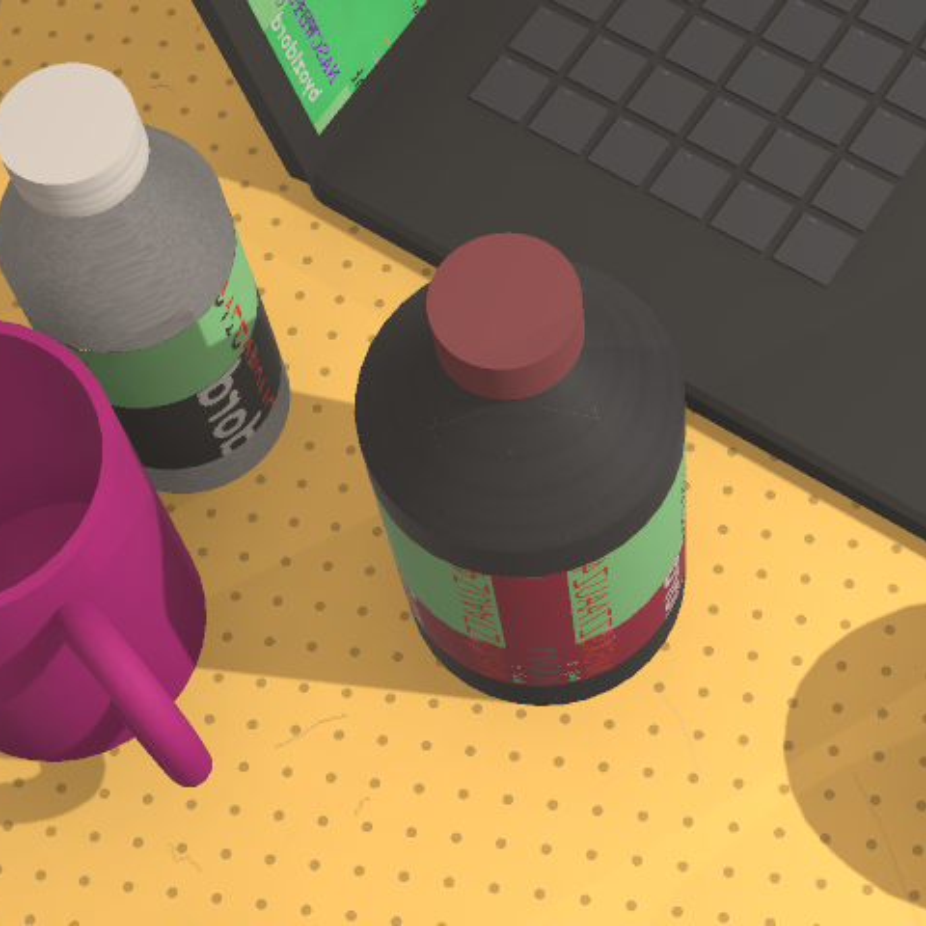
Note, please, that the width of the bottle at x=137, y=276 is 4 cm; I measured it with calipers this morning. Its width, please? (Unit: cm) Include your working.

Real span = 4.0 cm (as stated)
So the width is 4.0 cm.
